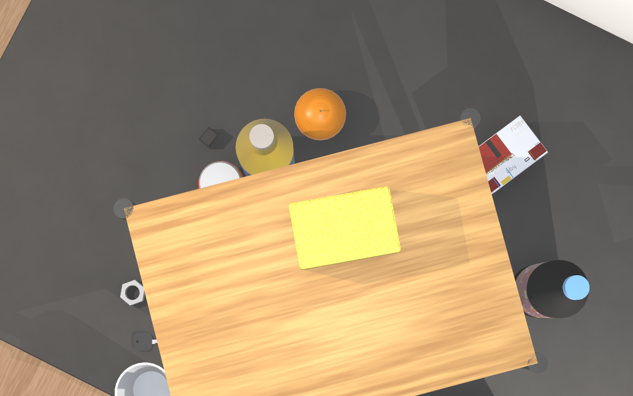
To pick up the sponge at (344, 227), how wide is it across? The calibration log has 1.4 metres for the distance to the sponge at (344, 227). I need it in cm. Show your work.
Depth = 140.0 cm (from the question)
Edges: (338, 194), (350, 261)
Apparent size = √((350 - 338)² + (261 - 194)²) = 68 px
Focal length ≈ 1370 px
Physical size = depth × apparent size / focal length = 140.0 × 68 / 1370 = 6.9 cm
